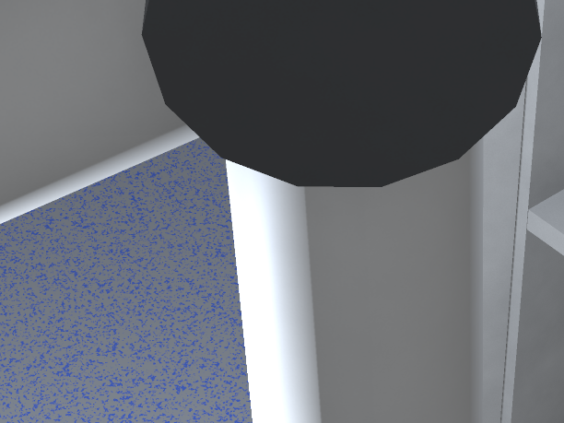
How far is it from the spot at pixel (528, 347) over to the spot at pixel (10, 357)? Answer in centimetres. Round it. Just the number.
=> 41
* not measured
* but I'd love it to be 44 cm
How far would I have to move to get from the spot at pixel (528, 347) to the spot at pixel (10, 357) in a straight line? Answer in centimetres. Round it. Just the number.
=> 41
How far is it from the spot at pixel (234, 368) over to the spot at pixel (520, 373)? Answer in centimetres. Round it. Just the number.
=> 25
